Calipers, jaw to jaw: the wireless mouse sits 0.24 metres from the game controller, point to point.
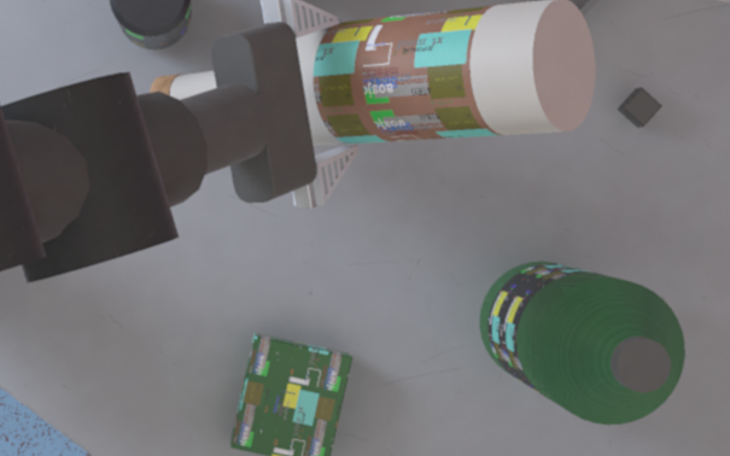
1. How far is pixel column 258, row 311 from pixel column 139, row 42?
0.214 metres.
